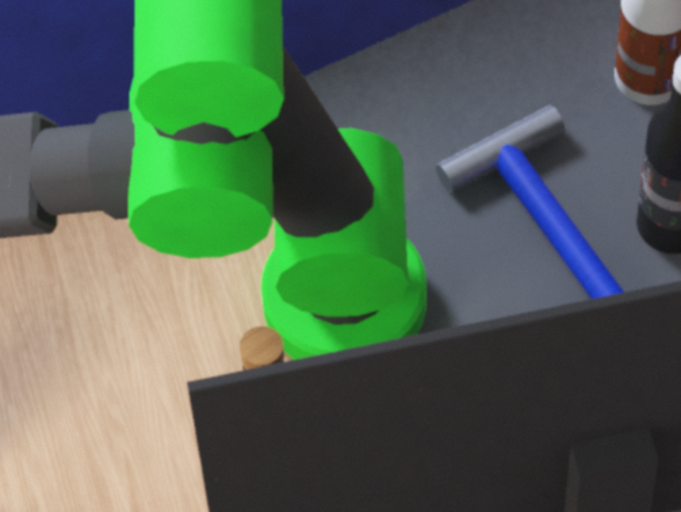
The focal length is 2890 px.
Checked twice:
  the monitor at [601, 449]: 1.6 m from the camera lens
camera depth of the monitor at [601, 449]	1.6 m
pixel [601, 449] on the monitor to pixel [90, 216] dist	0.49 m
